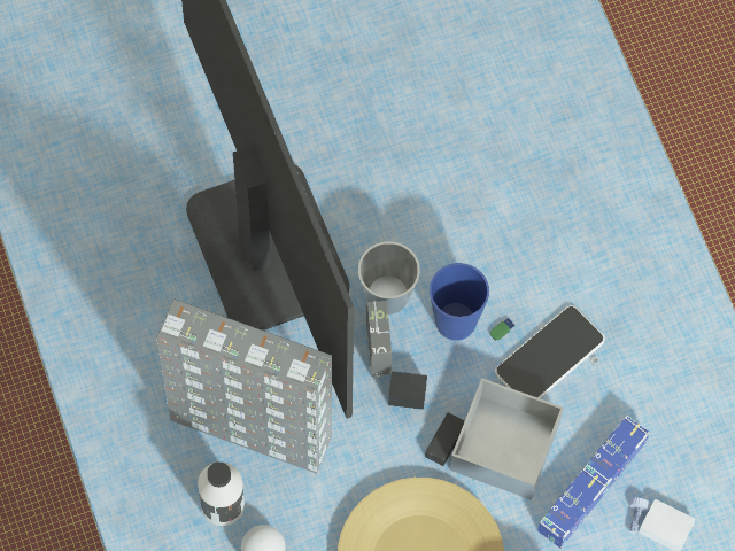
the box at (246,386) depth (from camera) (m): 3.37
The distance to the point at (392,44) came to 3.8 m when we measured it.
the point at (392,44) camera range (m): 3.8
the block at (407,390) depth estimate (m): 3.56
